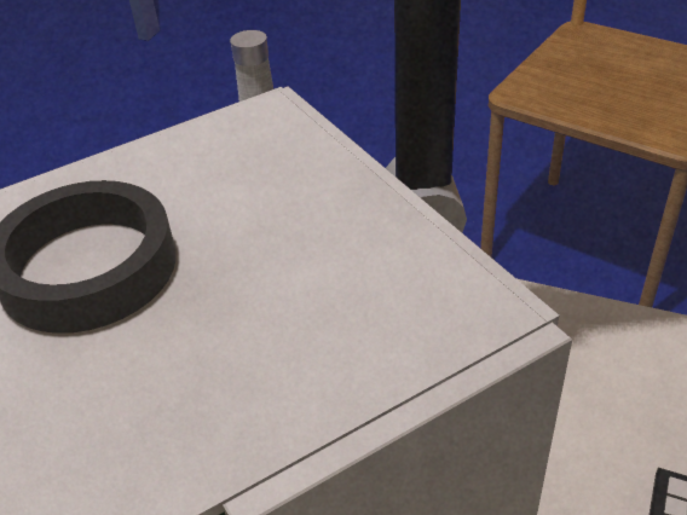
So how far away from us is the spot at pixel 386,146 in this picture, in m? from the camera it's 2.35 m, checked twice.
2.35 m.

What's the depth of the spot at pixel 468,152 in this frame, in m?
2.3 m.

